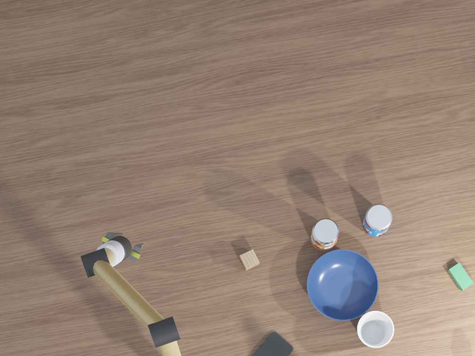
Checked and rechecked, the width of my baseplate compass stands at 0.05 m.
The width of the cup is 0.09 m.
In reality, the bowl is 0.18 m wide.
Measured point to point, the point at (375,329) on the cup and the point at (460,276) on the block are 0.25 m apart.
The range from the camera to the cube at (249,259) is 5 m.
